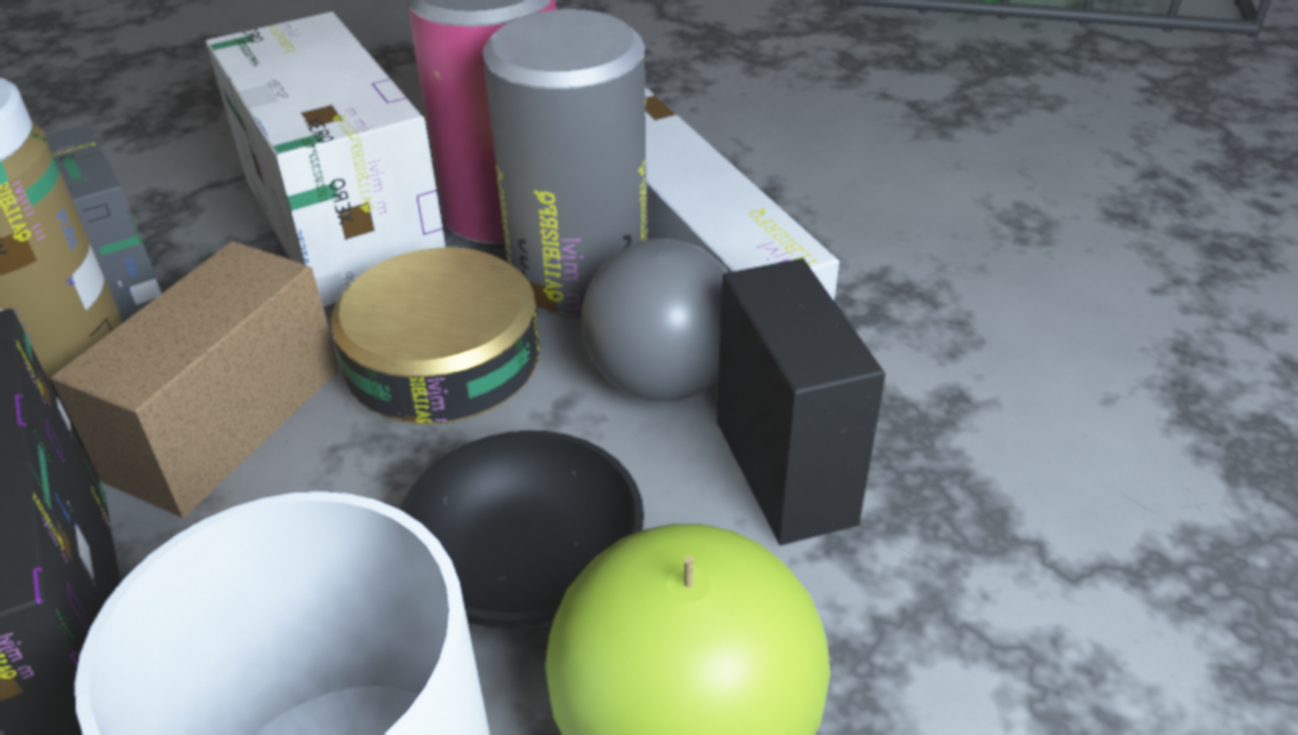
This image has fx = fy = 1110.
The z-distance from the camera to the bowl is 41.5 cm.
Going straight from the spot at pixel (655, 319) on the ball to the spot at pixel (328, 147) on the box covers 16.6 cm.
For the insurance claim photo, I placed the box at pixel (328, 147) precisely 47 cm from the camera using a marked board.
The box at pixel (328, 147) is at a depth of 47 cm.
